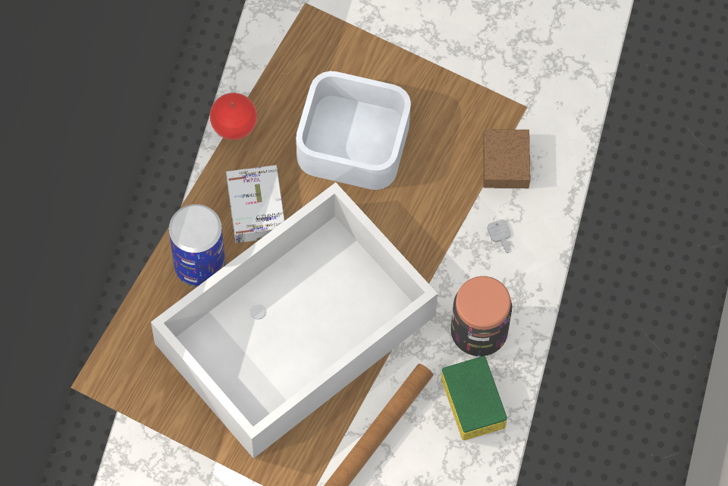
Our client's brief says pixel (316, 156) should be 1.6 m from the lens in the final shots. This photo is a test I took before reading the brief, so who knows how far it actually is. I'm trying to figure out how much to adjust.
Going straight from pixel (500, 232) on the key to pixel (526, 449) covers 0.93 m.
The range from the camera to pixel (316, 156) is 3.23 m.
